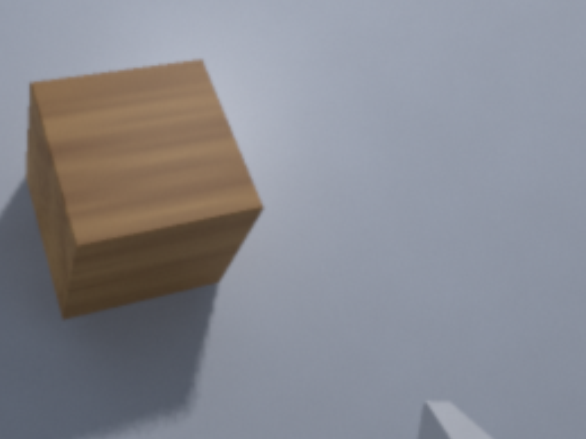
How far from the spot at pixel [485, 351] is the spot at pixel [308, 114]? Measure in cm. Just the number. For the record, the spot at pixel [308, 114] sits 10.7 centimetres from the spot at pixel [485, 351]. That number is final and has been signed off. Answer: 10.7
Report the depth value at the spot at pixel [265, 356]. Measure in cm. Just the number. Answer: 25
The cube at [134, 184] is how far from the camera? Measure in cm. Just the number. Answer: 20.3
